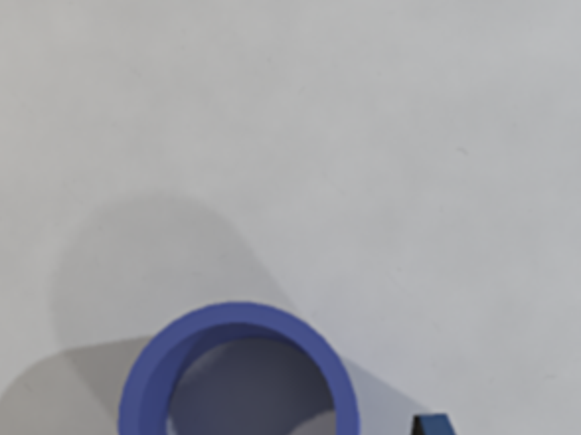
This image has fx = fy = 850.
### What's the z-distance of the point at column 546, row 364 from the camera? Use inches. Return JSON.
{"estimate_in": 14.2}

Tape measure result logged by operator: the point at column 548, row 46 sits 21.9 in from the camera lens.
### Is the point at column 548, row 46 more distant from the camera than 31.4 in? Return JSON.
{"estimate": false}

